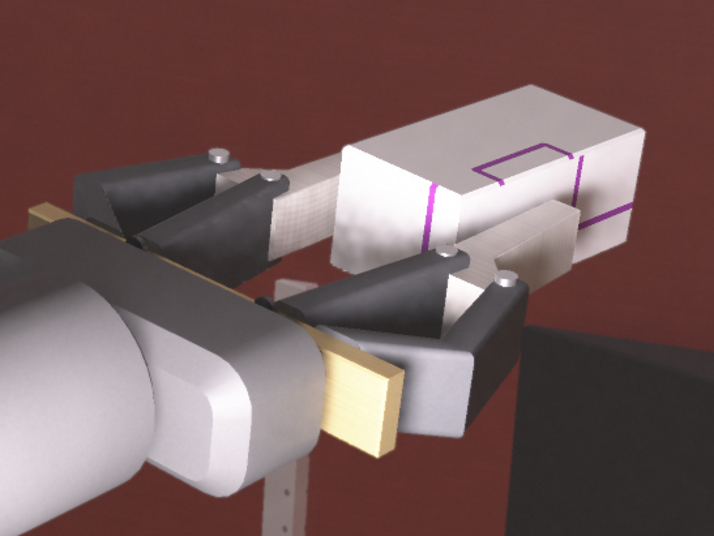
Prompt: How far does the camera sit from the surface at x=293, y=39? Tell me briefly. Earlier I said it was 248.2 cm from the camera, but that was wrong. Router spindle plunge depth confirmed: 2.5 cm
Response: Seen from the camera, the surface at x=293, y=39 lies at a depth of 280.5 cm.

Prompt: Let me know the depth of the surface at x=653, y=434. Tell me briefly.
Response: The z-distance from the camera to the surface at x=653, y=434 is 268.9 cm.

